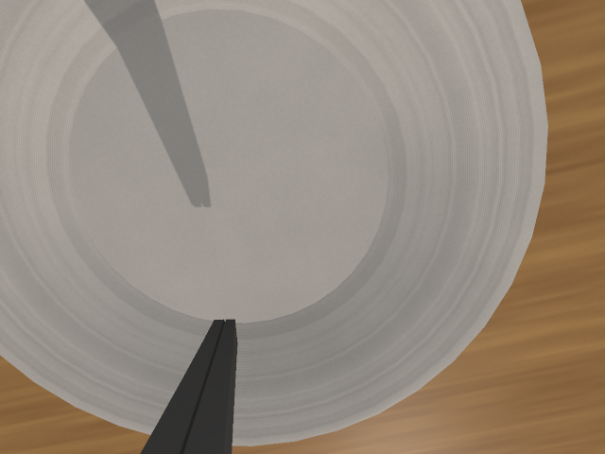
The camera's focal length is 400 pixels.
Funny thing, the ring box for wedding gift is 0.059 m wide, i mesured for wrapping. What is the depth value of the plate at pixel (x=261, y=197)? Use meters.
0.12 m
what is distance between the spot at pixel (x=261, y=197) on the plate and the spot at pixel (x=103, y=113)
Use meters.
0.05 m
